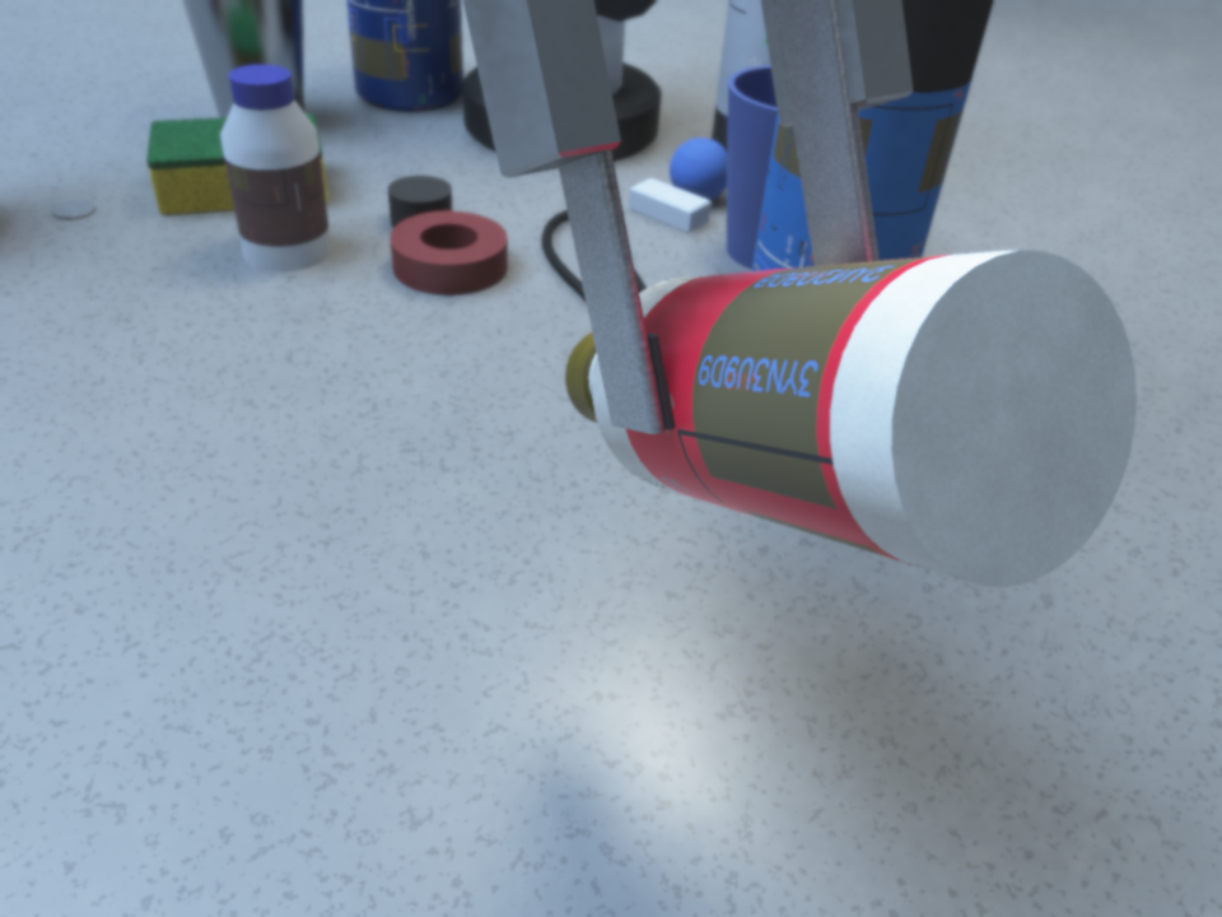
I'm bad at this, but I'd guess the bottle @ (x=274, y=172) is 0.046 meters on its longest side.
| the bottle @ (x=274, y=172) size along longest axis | 0.104 meters. |
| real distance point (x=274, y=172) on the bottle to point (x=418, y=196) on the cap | 0.092 meters. |
